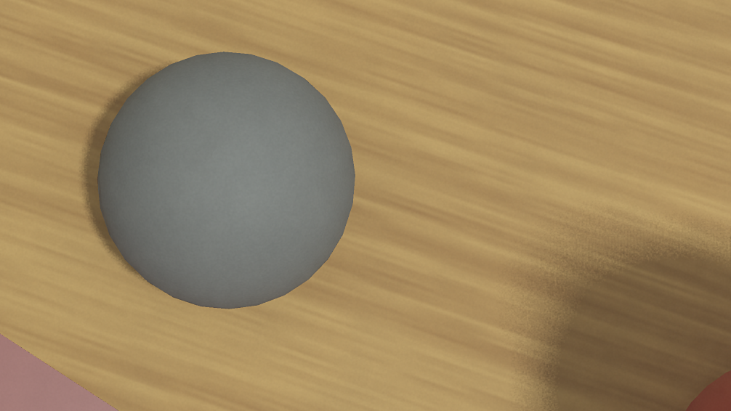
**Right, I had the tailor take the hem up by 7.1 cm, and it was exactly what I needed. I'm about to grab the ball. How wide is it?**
~6.4 cm.

